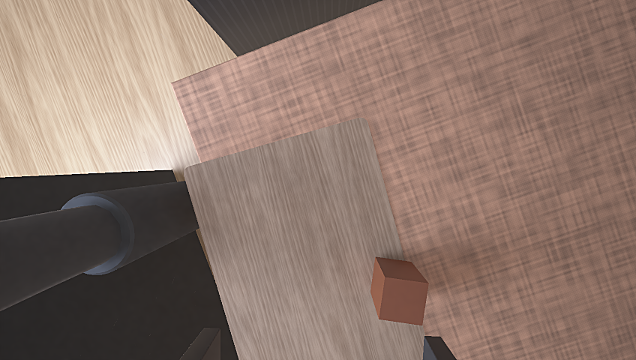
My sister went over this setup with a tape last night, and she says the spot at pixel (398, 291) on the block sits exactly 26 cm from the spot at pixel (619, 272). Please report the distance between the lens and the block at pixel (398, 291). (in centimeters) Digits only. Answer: 28.4
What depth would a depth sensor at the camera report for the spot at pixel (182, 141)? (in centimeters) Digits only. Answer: 101
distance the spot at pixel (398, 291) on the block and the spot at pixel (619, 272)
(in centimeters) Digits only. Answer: 26
